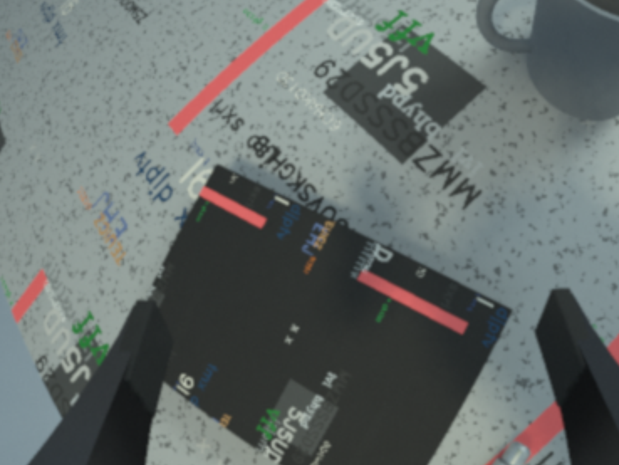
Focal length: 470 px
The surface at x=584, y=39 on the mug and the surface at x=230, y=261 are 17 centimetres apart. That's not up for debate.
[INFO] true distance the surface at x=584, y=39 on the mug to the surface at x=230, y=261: 17 centimetres
